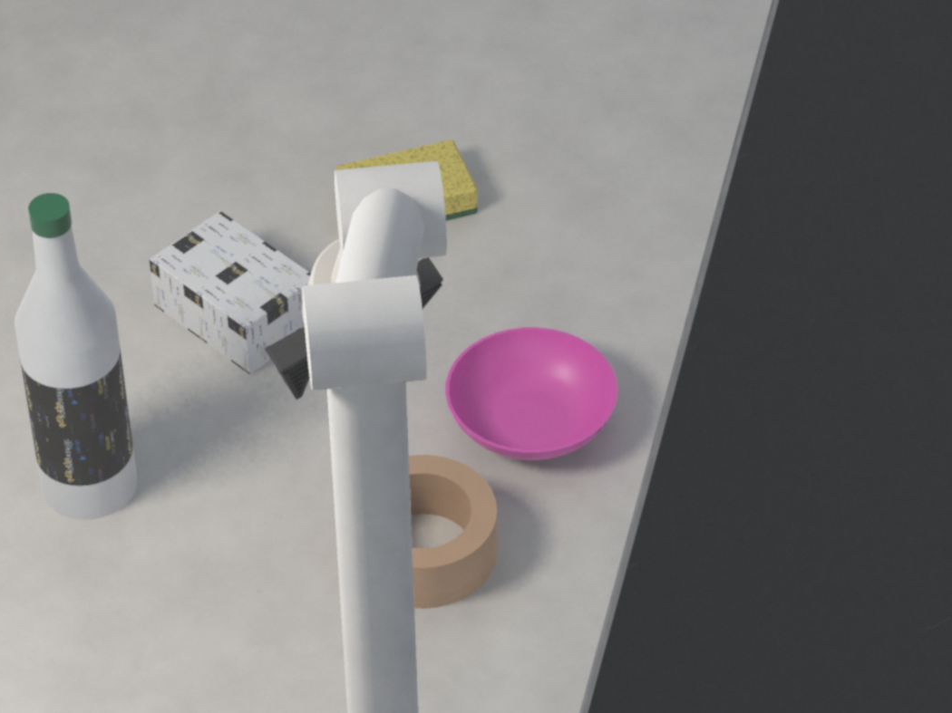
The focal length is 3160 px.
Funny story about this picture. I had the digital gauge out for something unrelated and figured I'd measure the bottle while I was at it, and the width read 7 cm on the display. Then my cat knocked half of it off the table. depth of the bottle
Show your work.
Real size = 7.0 cm (from the question)
Edge pixels: (21, 362), (120, 349)
Apparent size = √((120 − 21)² + (362 − 349)²) = 100 px
Depth = focal length × real size / apparent size = 3160 × 7.0 / 100 = 221.2 cm
